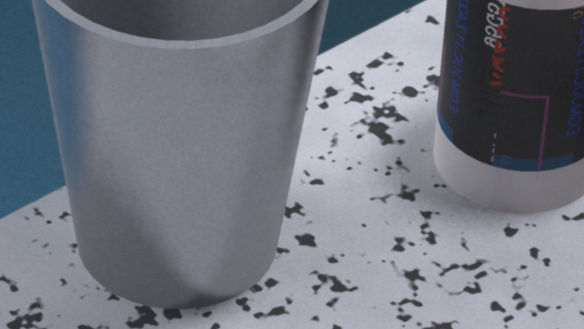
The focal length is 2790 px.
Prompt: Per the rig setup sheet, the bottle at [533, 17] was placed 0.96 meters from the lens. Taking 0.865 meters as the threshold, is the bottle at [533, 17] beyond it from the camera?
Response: Yes.

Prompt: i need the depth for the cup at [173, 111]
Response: 0.9 meters.

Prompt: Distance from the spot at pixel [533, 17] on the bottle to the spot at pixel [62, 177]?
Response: 1.907 meters.

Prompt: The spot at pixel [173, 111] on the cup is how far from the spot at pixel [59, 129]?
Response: 0.062 meters.

